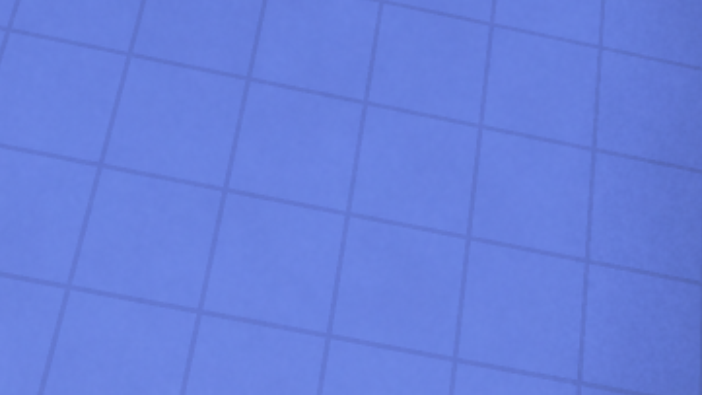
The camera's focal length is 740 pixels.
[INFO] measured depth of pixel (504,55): 392 mm.
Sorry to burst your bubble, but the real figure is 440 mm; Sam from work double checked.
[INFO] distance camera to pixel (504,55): 440 mm.
